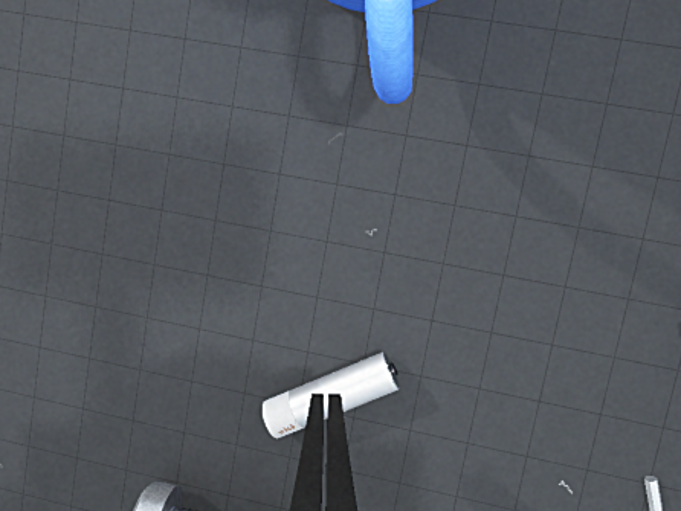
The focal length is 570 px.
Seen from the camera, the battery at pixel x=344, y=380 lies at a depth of 210 mm.
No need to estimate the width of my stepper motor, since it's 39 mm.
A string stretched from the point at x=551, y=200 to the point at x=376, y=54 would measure 107 mm.
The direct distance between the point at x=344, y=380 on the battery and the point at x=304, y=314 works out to 29 mm.
